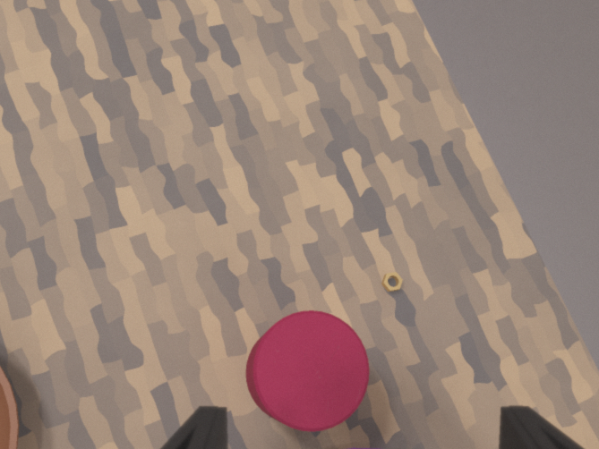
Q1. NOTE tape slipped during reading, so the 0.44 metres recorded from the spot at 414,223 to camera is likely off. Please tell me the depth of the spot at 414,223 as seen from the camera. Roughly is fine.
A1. About 0.35 metres.

